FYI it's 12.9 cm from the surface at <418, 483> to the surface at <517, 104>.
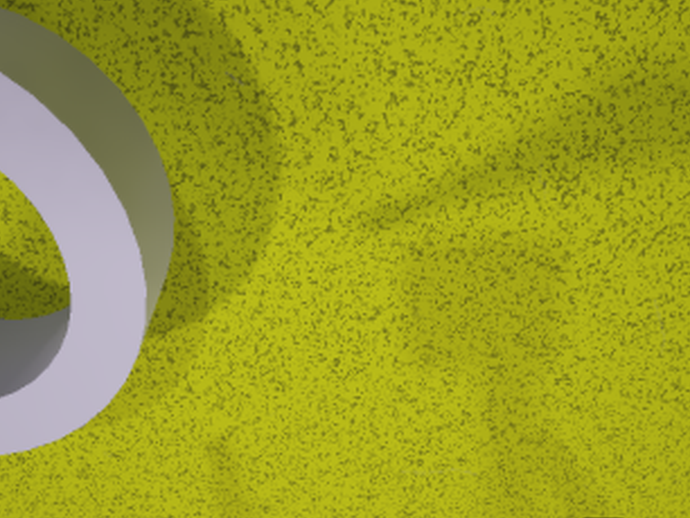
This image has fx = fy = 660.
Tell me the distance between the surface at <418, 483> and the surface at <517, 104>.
It comes to 12.9 cm.
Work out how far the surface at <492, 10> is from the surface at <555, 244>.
It comes to 6.5 cm.
